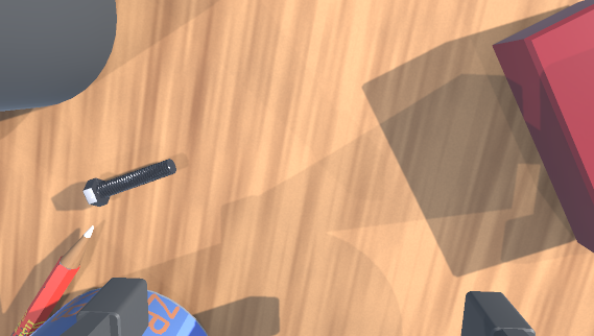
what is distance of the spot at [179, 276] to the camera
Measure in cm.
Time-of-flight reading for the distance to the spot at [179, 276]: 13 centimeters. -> 13
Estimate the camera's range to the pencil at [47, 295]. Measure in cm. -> 12.7
